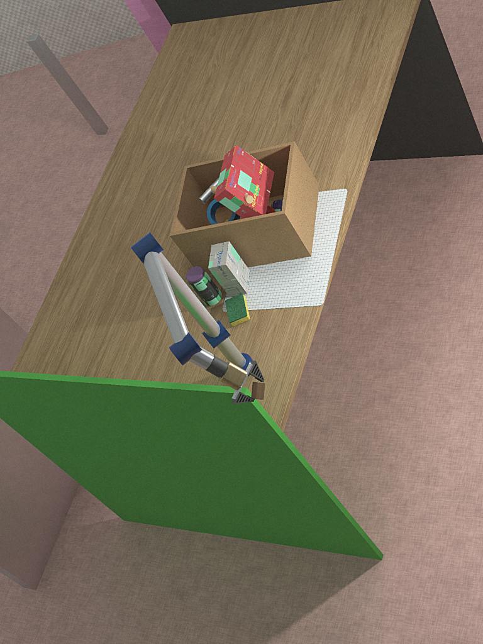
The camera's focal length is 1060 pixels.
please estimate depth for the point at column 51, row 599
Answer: 421 centimetres
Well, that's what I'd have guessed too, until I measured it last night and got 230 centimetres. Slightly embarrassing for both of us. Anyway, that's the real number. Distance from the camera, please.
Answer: 230 centimetres
